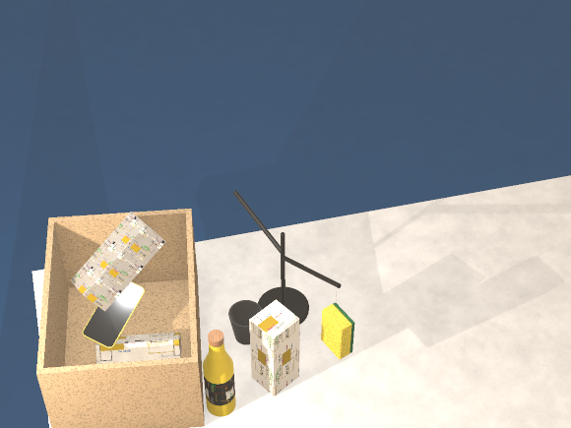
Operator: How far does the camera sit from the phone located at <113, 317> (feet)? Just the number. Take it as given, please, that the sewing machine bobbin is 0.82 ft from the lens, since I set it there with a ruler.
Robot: 7.5
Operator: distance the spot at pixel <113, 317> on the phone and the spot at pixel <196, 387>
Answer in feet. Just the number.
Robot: 0.9
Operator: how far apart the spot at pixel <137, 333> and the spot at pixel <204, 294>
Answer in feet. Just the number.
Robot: 0.6
